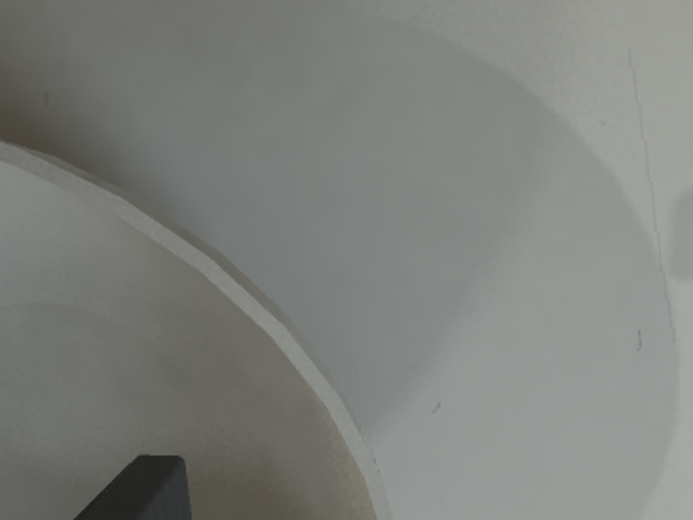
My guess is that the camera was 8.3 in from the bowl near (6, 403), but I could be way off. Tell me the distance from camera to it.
8.2 in
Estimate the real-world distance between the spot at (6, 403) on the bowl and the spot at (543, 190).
5.7 in
